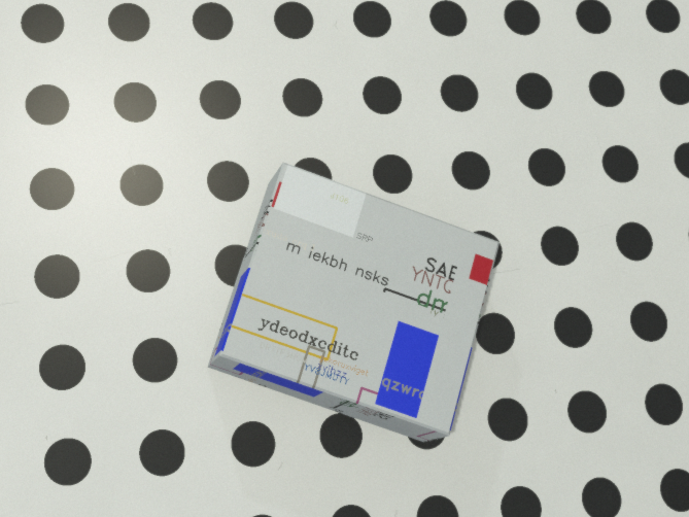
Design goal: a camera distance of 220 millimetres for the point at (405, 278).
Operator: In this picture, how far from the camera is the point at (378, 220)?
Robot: 435 millimetres
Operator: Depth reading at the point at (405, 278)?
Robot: 433 millimetres
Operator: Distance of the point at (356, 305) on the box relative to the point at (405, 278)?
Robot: 20 millimetres
